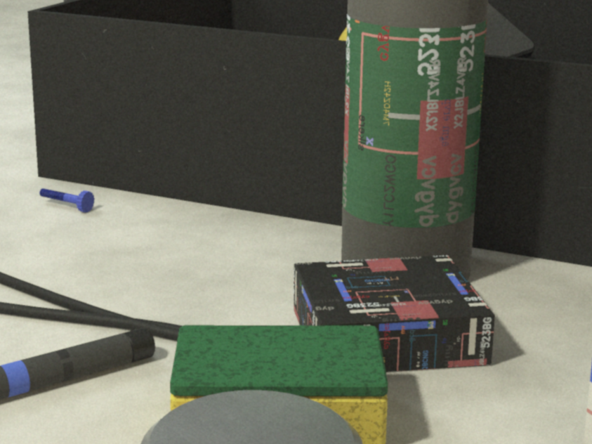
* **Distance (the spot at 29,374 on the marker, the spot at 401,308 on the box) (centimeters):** 17.9
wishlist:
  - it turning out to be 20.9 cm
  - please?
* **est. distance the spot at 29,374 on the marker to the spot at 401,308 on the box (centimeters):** 17.9
